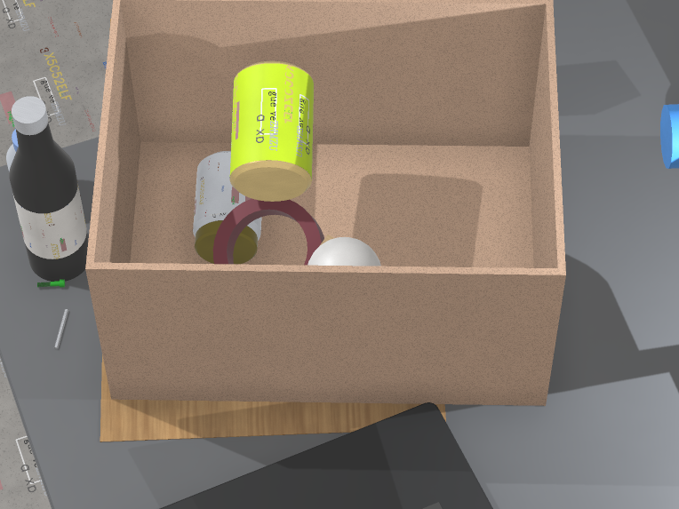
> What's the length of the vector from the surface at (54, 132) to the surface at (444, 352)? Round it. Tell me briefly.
Close to 1.4 m.
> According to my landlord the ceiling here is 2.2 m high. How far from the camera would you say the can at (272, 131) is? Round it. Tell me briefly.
Maybe 1.9 m.
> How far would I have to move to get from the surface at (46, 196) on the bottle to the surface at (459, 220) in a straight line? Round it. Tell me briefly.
My estimate is 0.4 m.
